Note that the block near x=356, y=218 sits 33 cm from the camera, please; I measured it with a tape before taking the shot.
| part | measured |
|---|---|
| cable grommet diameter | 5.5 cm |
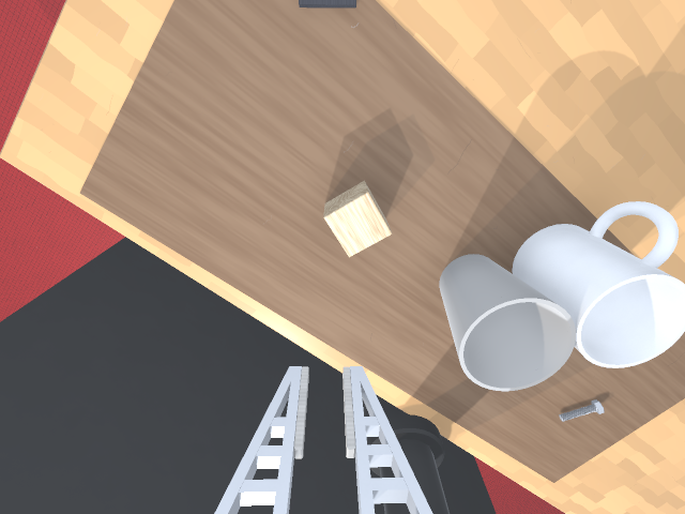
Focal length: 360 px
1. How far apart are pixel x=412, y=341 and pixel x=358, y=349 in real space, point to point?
approx. 7 cm
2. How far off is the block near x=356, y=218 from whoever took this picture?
33 cm
